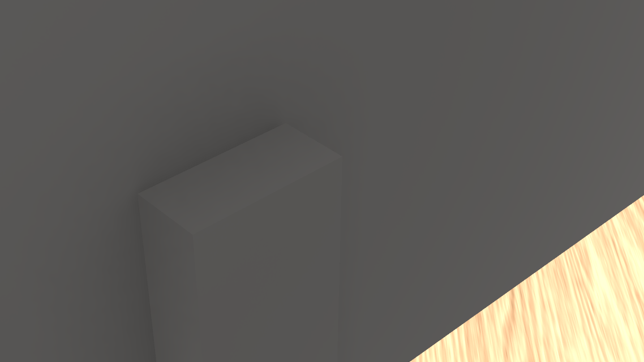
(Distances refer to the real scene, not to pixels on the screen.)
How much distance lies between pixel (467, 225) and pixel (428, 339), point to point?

around 55 mm

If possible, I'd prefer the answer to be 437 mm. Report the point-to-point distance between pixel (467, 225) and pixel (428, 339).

around 55 mm

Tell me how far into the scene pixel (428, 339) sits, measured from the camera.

around 456 mm

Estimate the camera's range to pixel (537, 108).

around 435 mm

